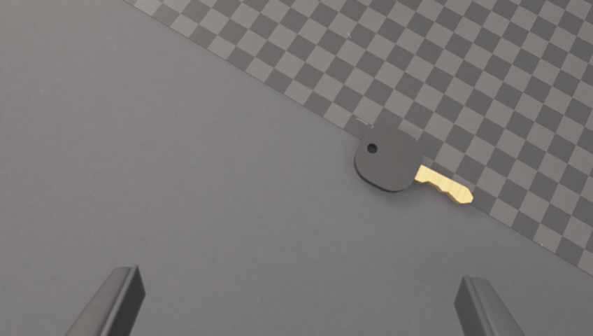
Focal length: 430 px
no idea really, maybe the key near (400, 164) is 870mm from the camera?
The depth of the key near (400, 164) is 156mm.
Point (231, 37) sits 170mm from the camera.
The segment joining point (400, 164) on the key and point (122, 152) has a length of 102mm.
